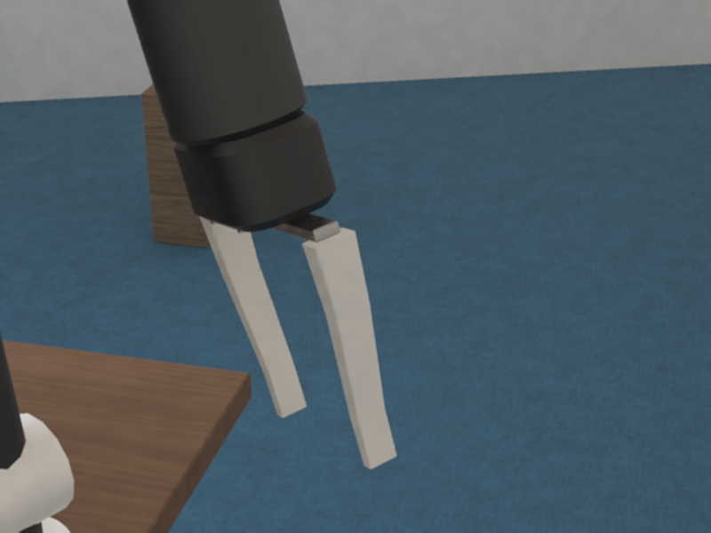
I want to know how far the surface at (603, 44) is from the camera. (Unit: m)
4.173

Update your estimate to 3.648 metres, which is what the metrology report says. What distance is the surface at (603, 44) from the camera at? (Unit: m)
3.648

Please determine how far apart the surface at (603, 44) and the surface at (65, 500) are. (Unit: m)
2.962

